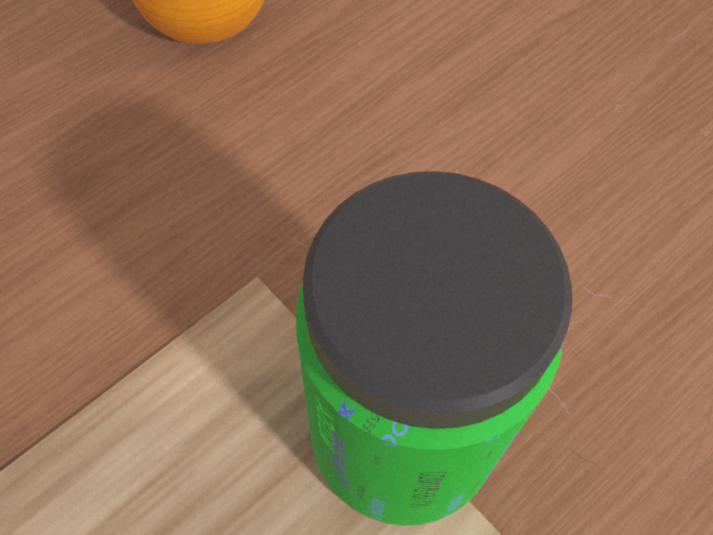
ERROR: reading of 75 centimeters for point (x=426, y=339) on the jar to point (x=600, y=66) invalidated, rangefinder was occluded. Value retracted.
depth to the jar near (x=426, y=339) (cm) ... 16
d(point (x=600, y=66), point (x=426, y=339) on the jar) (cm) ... 24
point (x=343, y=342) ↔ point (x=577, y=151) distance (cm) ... 20
